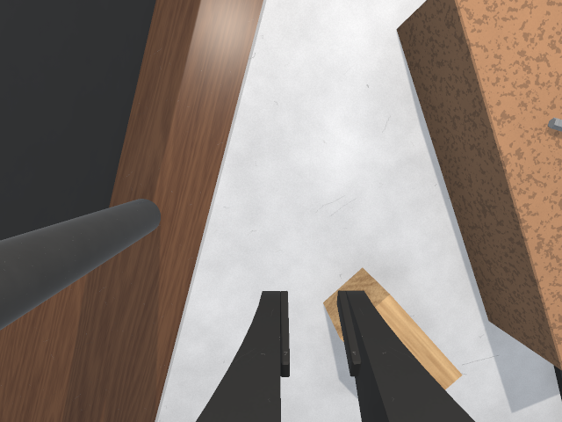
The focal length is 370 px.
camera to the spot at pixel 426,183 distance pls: It's roughly 24.8 centimetres from the lens.
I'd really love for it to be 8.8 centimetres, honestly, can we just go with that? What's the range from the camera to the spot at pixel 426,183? About 24.8 centimetres.
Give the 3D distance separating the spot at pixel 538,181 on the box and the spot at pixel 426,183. Estimated: 7.1 centimetres.
